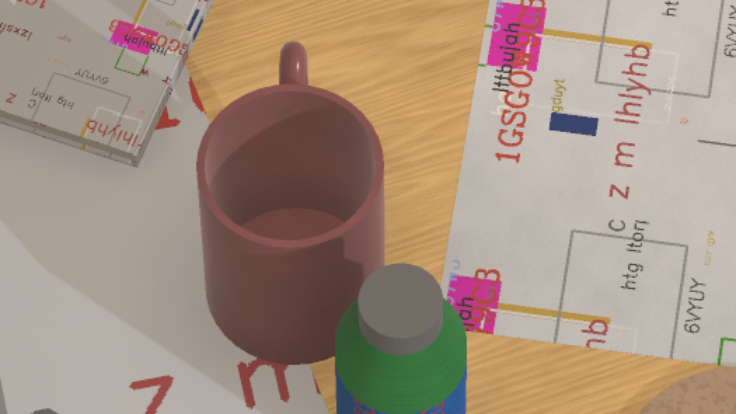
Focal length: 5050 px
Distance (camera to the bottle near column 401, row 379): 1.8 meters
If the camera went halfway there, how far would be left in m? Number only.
0.9
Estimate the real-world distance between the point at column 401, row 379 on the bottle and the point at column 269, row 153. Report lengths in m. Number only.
0.13
